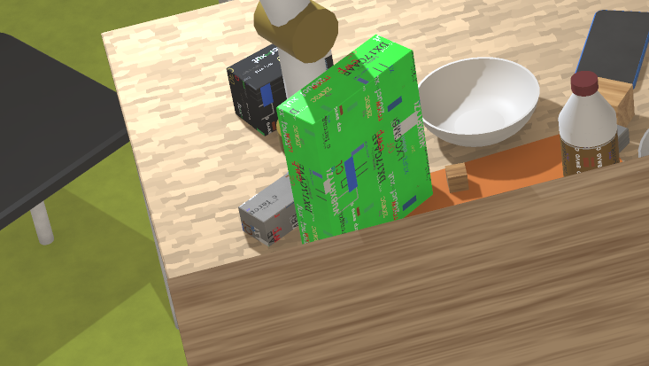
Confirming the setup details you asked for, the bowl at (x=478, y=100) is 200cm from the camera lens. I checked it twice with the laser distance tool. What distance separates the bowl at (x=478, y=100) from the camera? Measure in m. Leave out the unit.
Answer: 2
